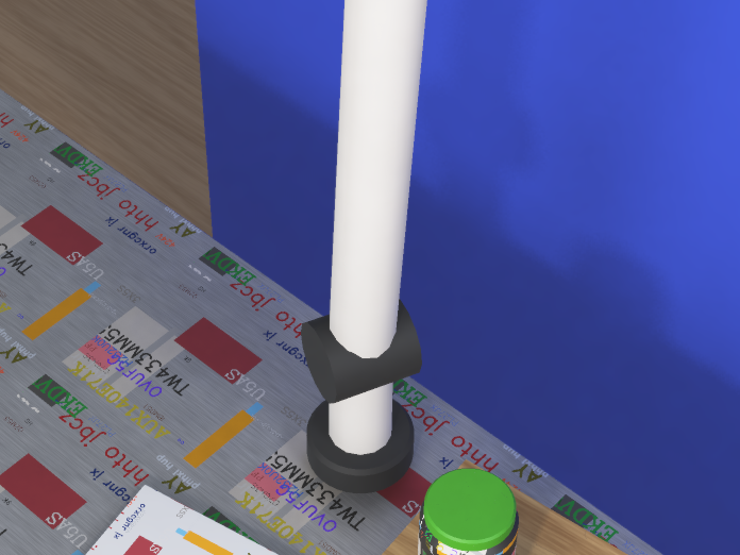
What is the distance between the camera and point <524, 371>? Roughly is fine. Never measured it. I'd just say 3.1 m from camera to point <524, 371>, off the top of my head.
It's about 2.3 m away.
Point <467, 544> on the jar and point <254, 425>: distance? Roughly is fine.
Straight line: 0.3 m.
